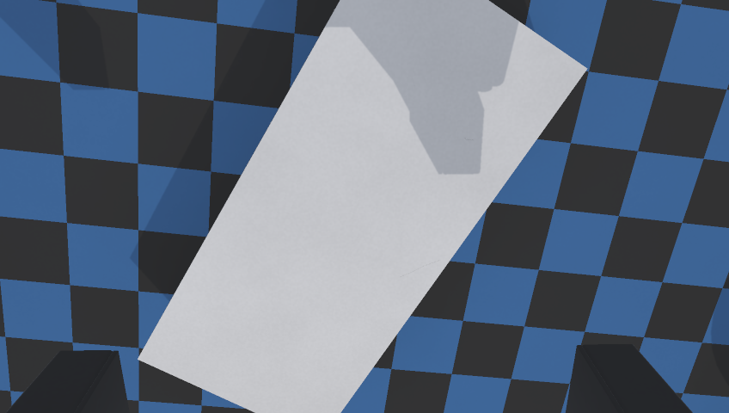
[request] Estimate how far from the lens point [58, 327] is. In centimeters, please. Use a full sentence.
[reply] Seen from the camera, point [58, 327] lies at a depth of 17.9 cm.
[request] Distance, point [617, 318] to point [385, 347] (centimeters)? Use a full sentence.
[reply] Measured in 3D, the distance from point [617, 318] to point [385, 347] is 8.5 cm.
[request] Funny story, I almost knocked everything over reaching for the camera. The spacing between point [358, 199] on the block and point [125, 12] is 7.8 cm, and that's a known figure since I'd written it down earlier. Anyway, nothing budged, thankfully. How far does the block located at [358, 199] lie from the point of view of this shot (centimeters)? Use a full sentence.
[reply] The camera is separated from the block located at [358, 199] by 13.6 cm.
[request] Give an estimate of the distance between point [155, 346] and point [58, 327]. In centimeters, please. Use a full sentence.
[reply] Measured in 3D, the distance from point [155, 346] to point [58, 327] is 5.2 cm.
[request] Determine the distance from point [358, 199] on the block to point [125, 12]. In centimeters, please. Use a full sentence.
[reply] Measured in 3D, the distance from point [358, 199] on the block to point [125, 12] is 7.8 cm.
